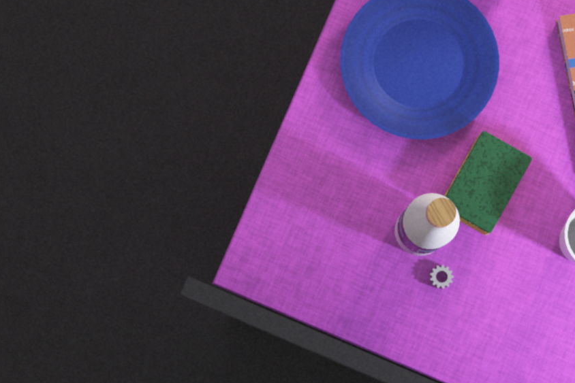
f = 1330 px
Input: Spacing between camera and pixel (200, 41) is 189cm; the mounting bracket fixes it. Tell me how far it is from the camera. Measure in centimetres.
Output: 189cm
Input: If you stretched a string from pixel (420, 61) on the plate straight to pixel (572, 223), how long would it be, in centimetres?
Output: 20cm
